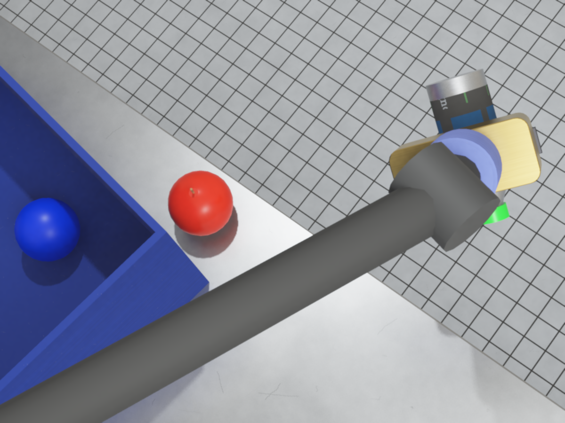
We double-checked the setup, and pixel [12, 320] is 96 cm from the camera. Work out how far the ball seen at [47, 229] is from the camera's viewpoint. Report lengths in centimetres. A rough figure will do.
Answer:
92 cm
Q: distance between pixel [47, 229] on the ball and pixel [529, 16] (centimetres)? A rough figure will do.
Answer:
127 cm
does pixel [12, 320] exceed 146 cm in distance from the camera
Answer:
no
